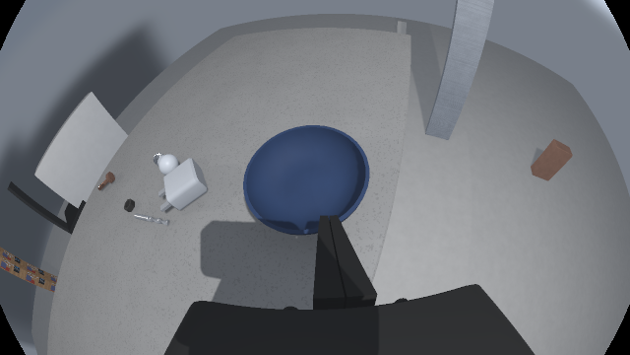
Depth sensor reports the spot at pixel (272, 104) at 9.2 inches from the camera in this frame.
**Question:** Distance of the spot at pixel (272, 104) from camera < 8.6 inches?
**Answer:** No

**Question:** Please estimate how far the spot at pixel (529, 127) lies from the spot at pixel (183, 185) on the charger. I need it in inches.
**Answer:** 88.1

